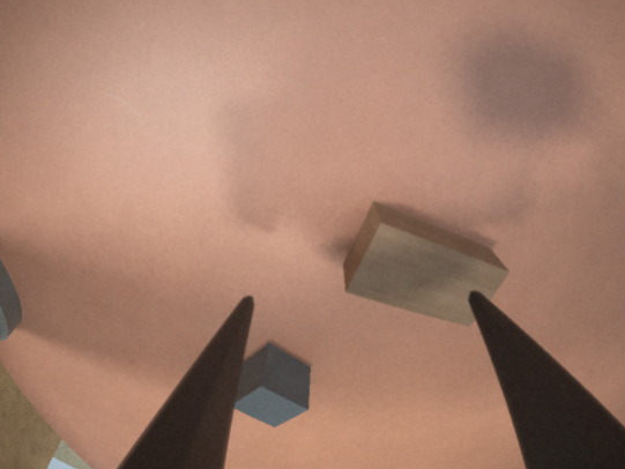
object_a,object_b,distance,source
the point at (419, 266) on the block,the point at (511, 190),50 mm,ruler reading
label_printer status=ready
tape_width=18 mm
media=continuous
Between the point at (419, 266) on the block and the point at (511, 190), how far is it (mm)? 50 mm
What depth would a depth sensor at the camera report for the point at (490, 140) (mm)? about 100 mm
